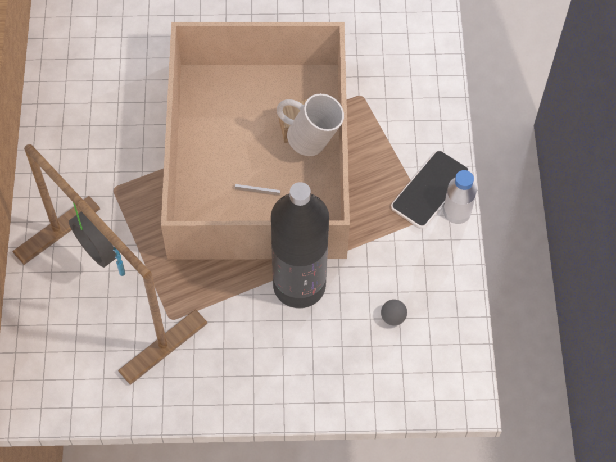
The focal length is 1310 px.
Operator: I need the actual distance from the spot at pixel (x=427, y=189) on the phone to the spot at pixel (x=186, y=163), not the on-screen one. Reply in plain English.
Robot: Between the spot at pixel (x=427, y=189) on the phone and the spot at pixel (x=186, y=163), the distance is 42 cm.
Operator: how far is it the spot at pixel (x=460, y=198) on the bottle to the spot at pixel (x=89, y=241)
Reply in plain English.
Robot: Between the spot at pixel (x=460, y=198) on the bottle and the spot at pixel (x=89, y=241), the distance is 61 cm.
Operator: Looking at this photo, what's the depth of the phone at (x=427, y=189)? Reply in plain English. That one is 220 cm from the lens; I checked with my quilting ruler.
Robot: Along the camera's viewing axis, the phone at (x=427, y=189) is 220 cm out.
